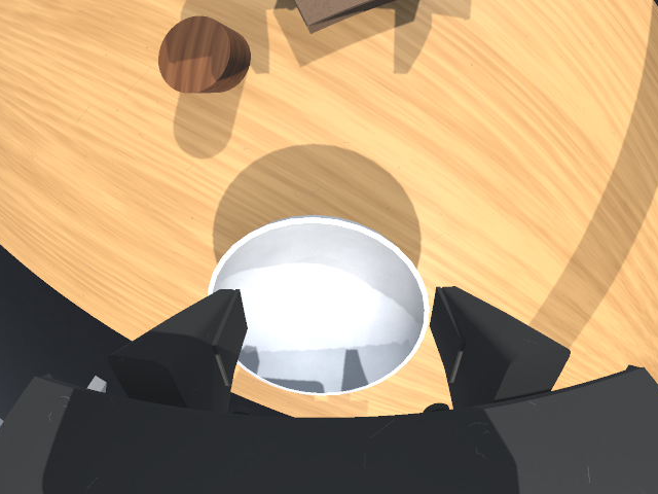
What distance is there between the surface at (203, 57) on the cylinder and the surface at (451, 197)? Approx. 16.6 centimetres.
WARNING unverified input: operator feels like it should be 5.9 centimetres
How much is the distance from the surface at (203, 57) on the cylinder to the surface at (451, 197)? Approx. 16.6 centimetres.
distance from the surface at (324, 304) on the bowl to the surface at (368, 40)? Approx. 17.5 centimetres.
